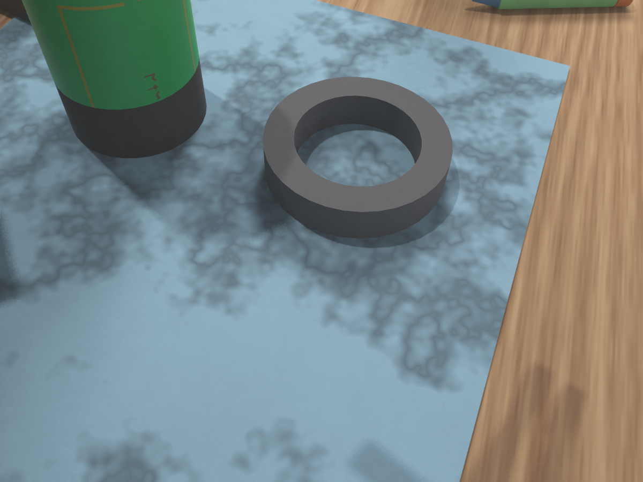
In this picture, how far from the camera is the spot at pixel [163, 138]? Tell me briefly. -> Depth: 38.9 centimetres.
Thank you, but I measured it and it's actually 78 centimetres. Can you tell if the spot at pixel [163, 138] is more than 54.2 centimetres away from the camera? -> yes
